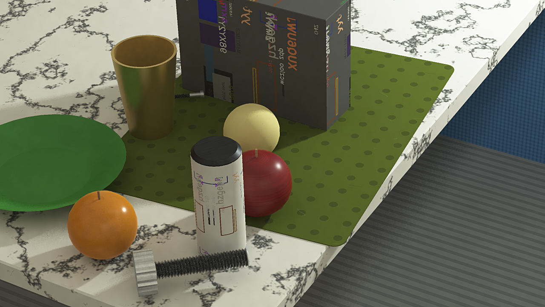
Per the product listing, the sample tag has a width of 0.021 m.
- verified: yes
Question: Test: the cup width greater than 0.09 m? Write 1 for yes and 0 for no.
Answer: 0

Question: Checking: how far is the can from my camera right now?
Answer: about 1.41 m

